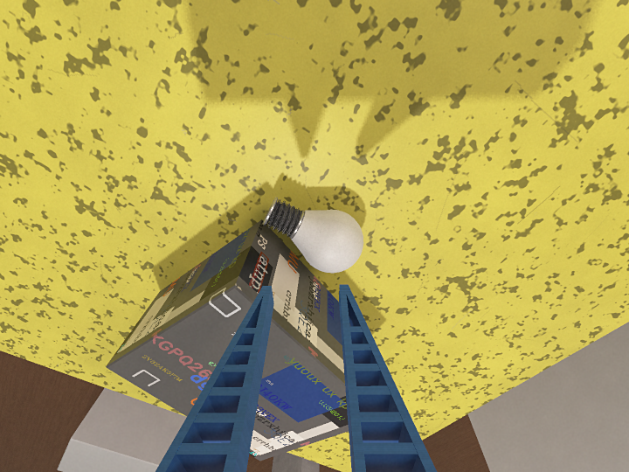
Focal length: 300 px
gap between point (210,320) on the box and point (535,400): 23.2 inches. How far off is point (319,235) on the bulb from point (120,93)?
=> 4.8 inches
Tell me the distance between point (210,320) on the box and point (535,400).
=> 23.2 inches
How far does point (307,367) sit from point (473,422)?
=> 22.8 inches
